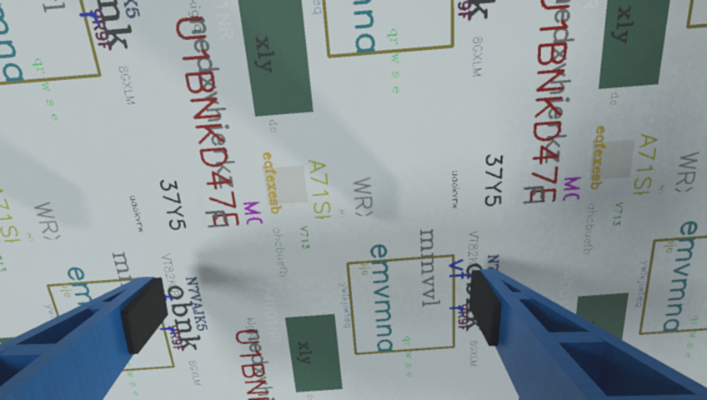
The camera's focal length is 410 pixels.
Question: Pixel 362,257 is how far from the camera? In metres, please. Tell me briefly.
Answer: 0.122 m from the camera.

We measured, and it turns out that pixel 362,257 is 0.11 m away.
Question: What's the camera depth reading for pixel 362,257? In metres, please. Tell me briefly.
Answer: You said it's 0.11 m.

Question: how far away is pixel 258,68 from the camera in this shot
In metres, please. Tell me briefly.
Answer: 0.095 m from the camera.

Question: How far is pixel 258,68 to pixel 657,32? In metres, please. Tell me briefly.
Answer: Straight line: 0.091 m.

